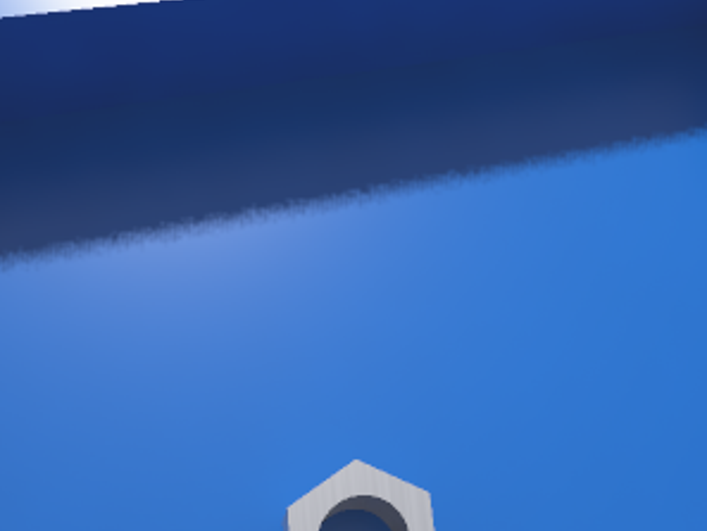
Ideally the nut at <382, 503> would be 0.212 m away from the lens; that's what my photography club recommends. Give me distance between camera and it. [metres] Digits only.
0.185

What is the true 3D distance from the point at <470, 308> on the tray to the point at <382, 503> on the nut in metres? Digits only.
0.049

